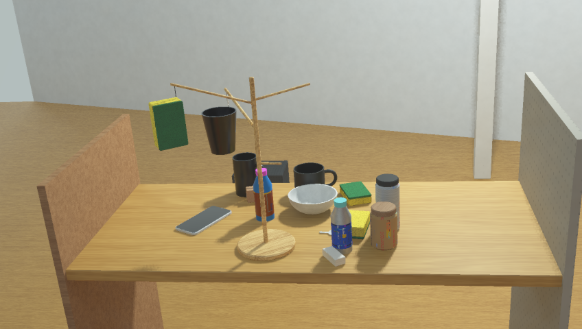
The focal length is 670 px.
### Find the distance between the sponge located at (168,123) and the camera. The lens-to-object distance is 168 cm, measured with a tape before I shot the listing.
168 cm

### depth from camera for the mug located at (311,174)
225 cm

